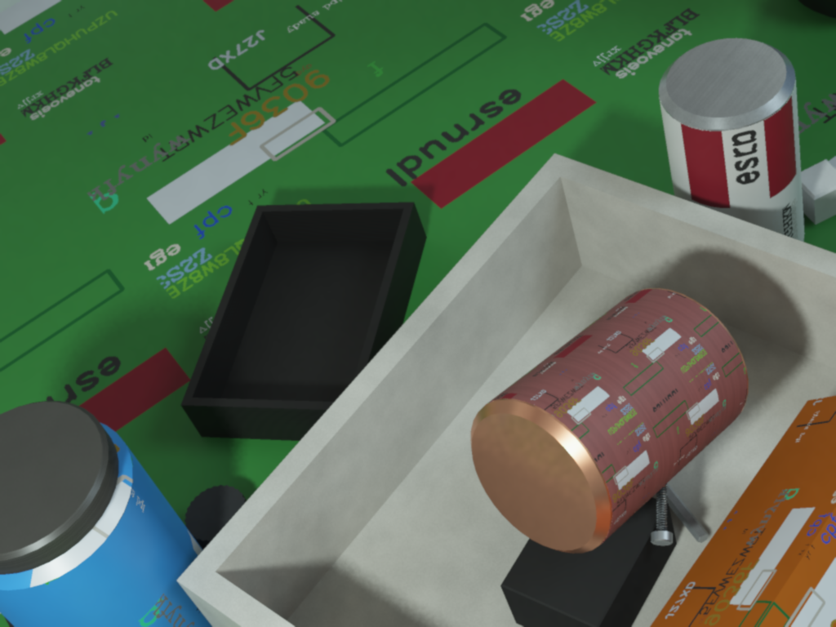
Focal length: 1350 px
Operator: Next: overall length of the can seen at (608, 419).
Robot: The overall length of the can seen at (608, 419) works out to 0.126 meters.
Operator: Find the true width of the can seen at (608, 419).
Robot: The physical width of the can seen at (608, 419) comes out to 0.072 meters.
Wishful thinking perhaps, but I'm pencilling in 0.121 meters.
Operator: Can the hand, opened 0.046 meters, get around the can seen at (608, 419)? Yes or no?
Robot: no
